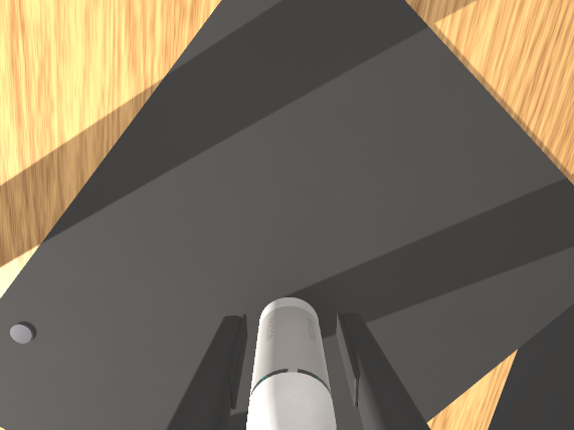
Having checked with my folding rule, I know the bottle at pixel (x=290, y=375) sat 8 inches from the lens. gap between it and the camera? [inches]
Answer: Depth: 8 inches.
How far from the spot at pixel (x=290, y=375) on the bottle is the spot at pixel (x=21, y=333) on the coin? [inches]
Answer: 9.8 inches
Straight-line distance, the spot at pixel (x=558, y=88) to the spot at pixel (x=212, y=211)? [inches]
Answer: 10.6 inches
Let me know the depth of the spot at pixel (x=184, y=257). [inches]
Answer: 11.3 inches from the camera.
